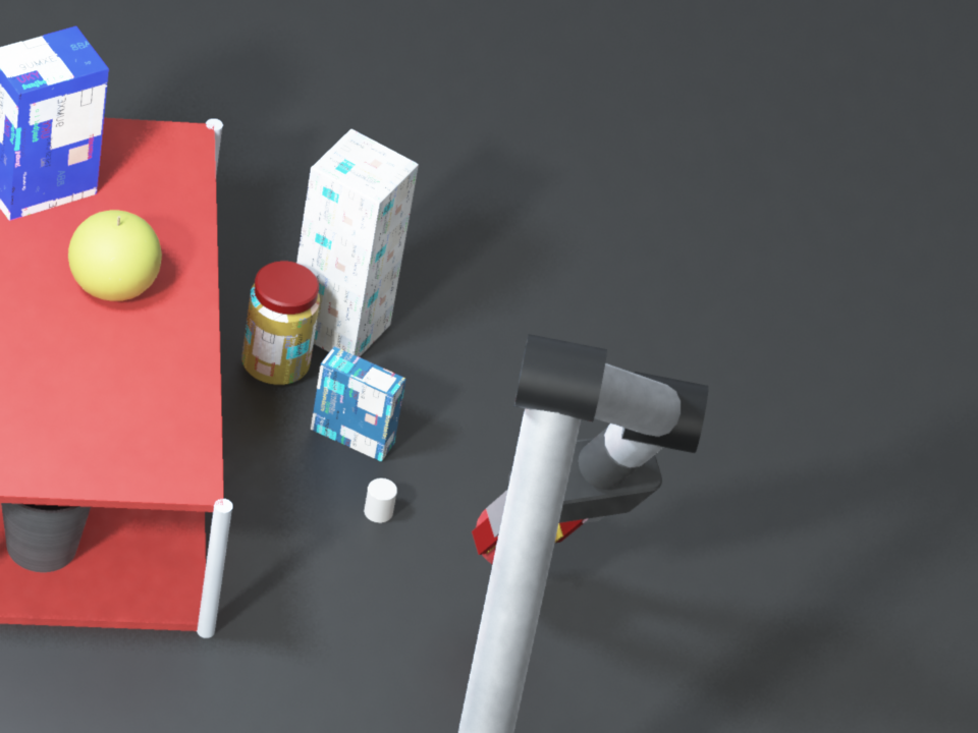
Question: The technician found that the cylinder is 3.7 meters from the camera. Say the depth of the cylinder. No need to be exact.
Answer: 3.7 meters.

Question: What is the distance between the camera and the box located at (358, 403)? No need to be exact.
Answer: 3.7 meters.

